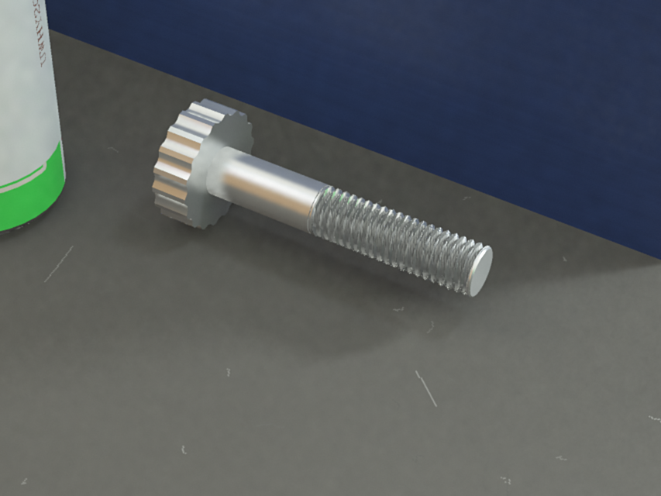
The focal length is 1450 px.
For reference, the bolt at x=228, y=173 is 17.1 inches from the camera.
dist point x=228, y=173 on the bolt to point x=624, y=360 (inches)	5.1
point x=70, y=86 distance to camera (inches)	20
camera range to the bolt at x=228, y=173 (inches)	17.1
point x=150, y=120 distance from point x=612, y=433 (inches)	7.7
